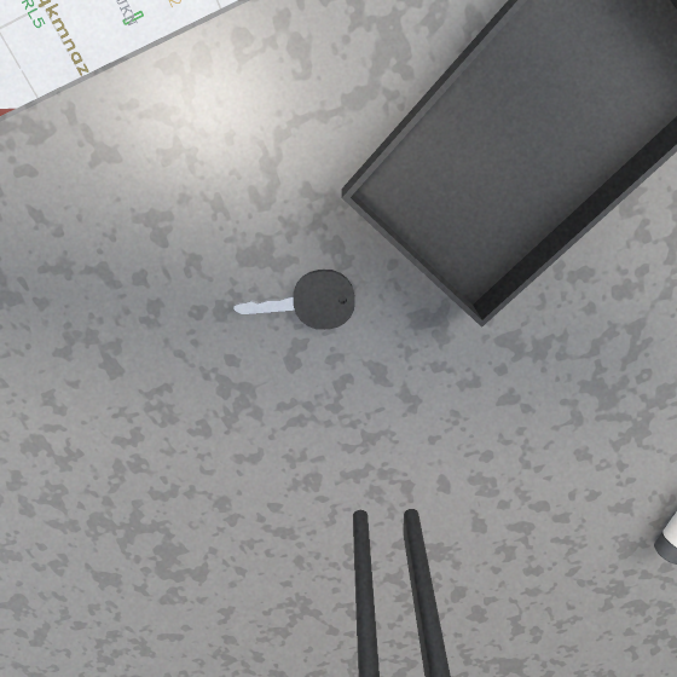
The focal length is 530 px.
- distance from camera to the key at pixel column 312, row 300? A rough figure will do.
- The key at pixel column 312, row 300 sits about 0.23 m away.
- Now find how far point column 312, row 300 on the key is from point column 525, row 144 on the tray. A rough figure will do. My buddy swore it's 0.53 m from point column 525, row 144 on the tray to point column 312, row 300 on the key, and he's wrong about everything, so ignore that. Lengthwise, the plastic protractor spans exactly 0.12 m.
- Close to 0.1 m.
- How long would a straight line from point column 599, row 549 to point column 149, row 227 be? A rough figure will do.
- Approximately 0.29 m.
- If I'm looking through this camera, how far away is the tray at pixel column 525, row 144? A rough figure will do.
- Roughly 0.21 m from the viewpoint.
